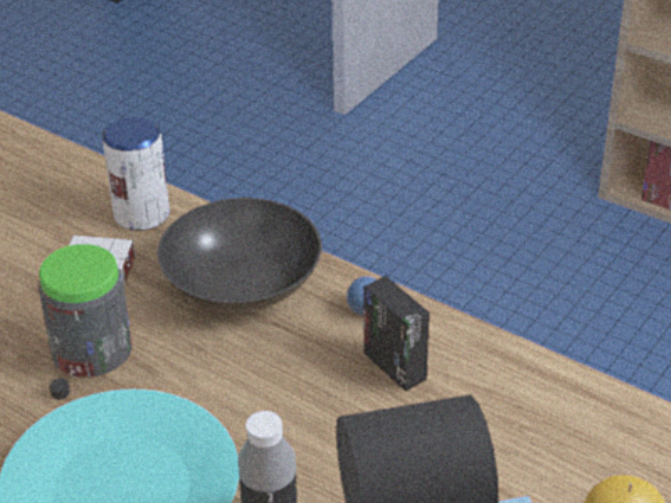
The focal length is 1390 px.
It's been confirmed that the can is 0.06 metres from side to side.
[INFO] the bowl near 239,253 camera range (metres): 1.51
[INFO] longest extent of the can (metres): 0.13
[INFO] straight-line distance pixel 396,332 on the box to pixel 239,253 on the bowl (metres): 0.26
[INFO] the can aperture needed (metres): 0.06
